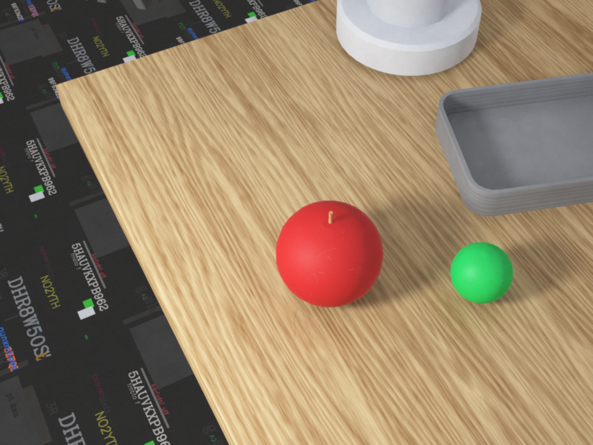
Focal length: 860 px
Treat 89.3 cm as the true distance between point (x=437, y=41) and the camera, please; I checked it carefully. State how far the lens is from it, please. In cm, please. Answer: 89.3 cm
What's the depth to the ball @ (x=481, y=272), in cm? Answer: about 70 cm
